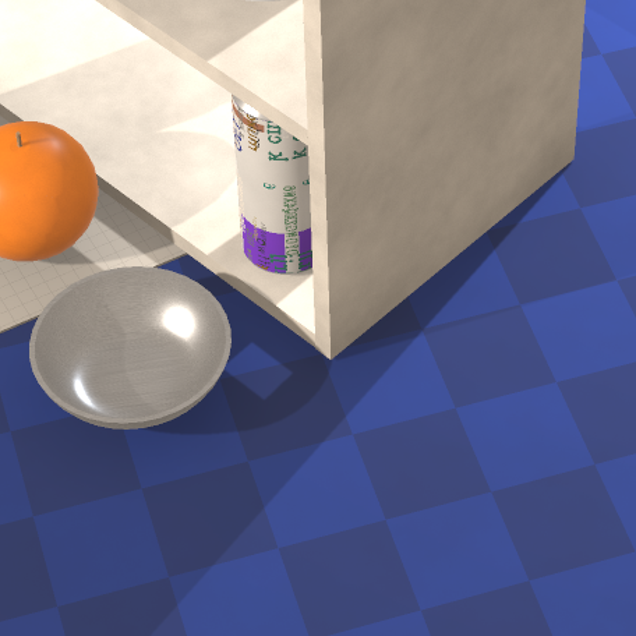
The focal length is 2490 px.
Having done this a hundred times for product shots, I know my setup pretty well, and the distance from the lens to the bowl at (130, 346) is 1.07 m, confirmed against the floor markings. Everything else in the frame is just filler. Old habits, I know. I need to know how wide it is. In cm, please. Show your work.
Distance ≈ 107.0 cm, as given
Edges: (29, 347), (229, 347)
Apparent size = 229 - 29 = 200 px
True size = distance * apparent size / focal length = 107.0 * 200 / 2490 = 8.6 cm
